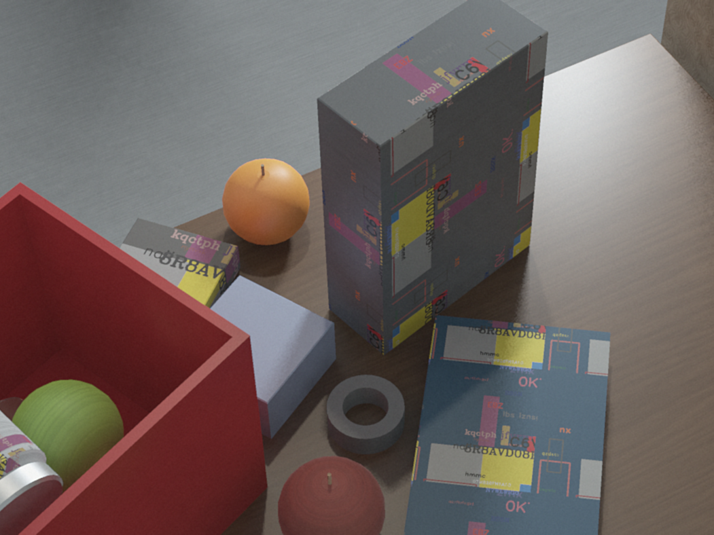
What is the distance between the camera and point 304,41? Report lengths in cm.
254.7

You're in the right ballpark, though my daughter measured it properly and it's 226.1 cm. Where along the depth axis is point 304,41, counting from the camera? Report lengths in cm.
226.1

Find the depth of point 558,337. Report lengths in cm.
107.2

